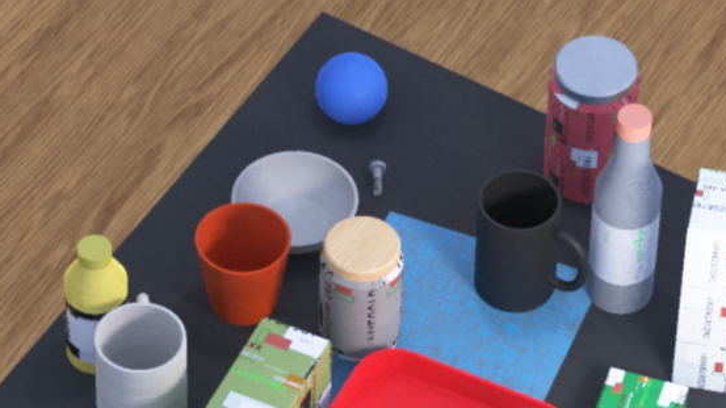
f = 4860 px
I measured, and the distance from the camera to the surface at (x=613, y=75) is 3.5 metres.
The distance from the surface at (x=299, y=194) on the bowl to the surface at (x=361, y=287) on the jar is 0.2 metres.
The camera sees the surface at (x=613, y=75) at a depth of 3.5 metres.
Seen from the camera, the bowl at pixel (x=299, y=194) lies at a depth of 3.6 metres.
